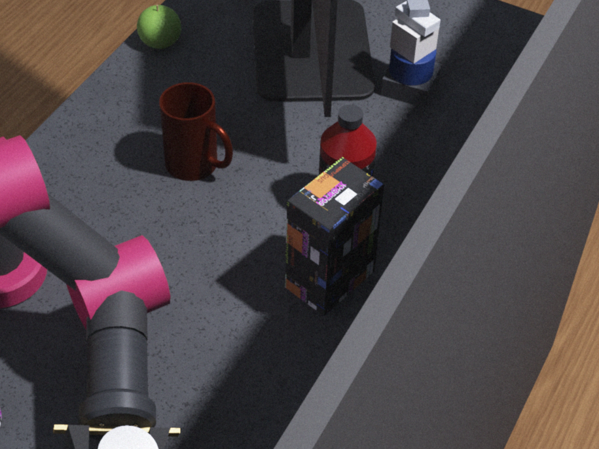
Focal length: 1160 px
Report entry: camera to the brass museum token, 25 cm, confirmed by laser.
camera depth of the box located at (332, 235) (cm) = 129.7
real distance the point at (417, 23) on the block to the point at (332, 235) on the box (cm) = 40.5
